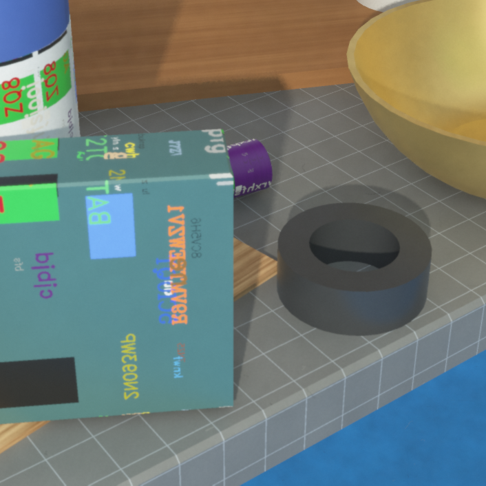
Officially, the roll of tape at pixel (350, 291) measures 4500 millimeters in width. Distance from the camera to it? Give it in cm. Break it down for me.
4500 millimeters can't be right, so I'll go by the picture.
True size ≈ 5.2 cm
Edge pixels: (277, 266), (429, 272)
Size in pixels = √((429 - 277)² + (272 - 266)²) = 152 px
Focal length ≈ 1110 px
Distance = focal length × true size / size in pixels = 1110 × 5.2 / 152 = 38.0 cm
